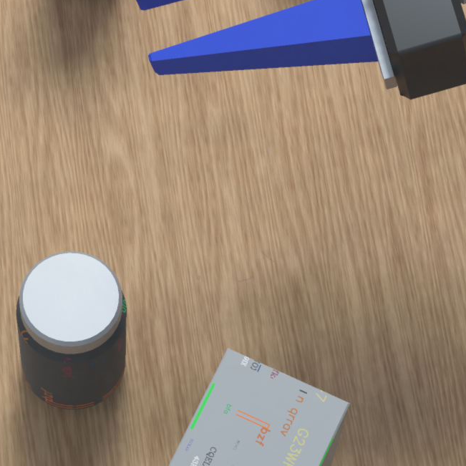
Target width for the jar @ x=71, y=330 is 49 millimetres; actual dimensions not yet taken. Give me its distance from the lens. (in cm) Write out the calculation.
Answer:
Actual span ≈ 5.8 cm
Endpoints: (18, 330), (125, 330)
Span in pixels = 125 − 18 = 107 px
Focal length ≈ 2080 px
Distance = focal length × actual span / span in pixels = 2080 × 5.8 / 107 = 112.7 cm
